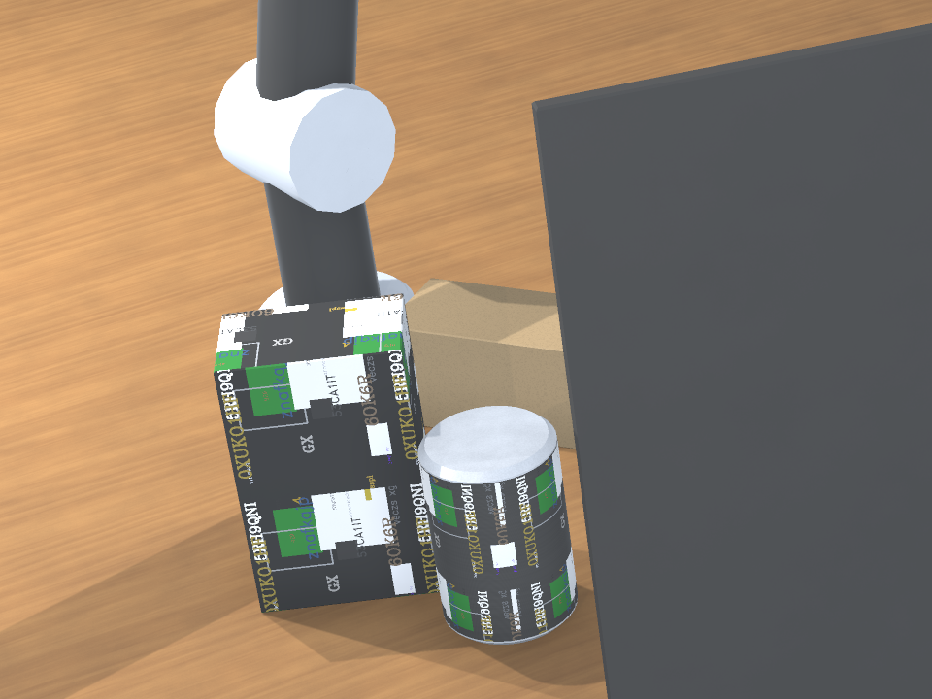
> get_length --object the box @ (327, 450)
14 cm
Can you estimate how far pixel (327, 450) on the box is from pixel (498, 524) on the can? 9 cm
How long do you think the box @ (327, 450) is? 14 cm
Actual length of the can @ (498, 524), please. 11 cm
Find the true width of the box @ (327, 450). 8 cm
